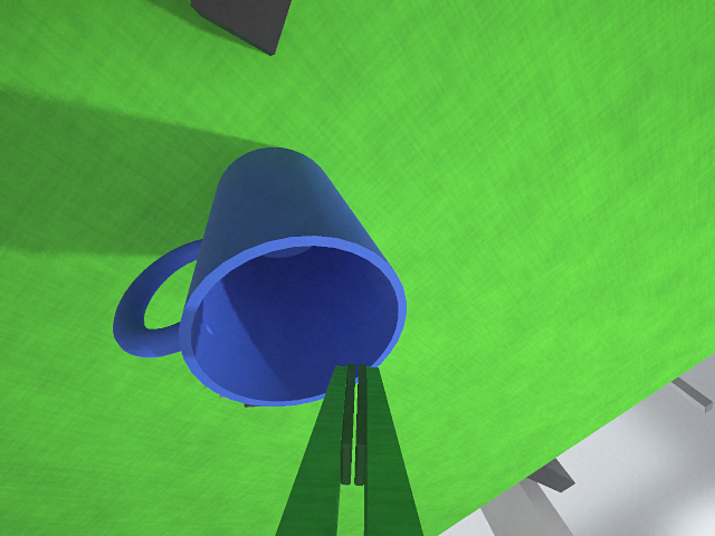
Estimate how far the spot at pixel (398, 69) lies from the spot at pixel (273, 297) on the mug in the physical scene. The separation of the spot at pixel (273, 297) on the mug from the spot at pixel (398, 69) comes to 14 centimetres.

14 centimetres

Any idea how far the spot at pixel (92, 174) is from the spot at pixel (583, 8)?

28.2 centimetres

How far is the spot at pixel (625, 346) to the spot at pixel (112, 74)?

59.5 centimetres

